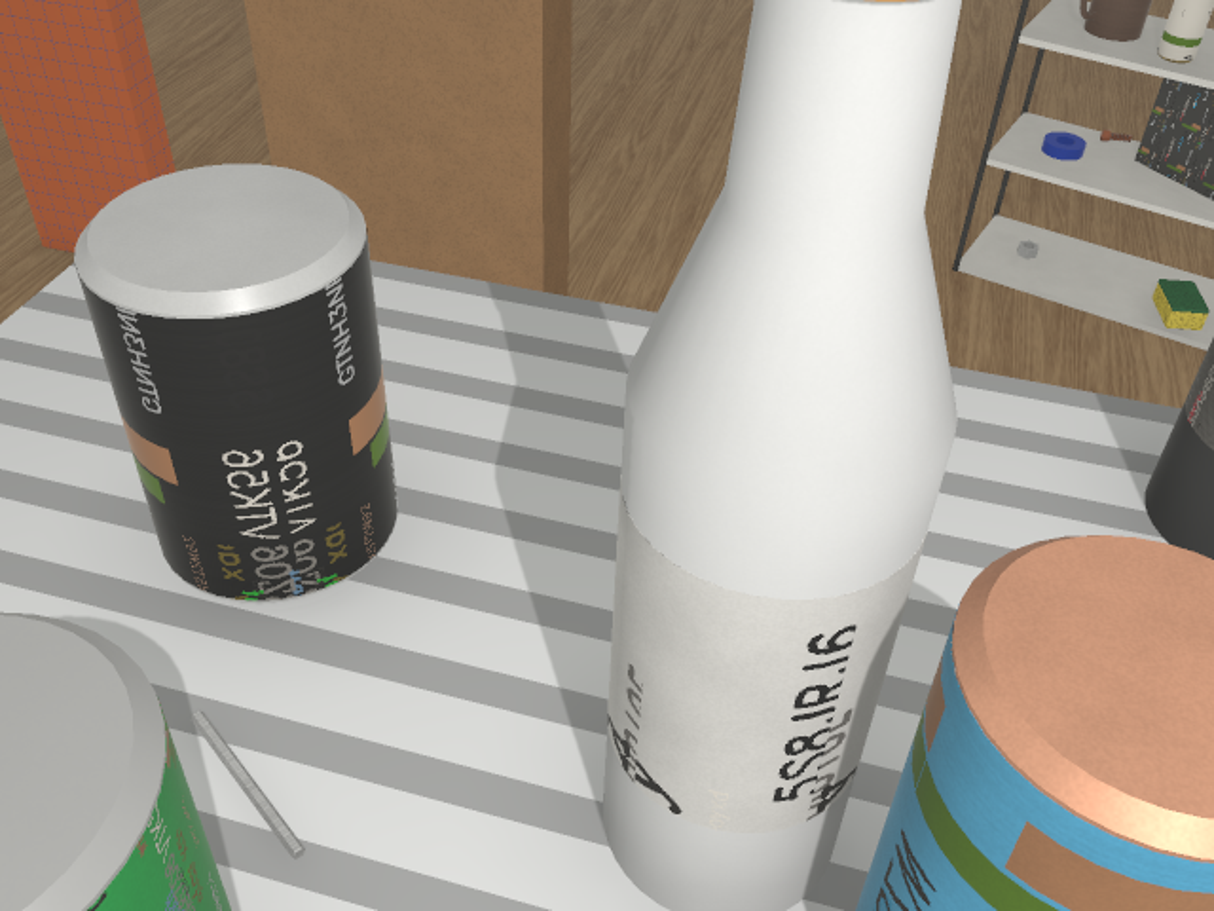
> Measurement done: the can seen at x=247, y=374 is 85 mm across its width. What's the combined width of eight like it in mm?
680 mm
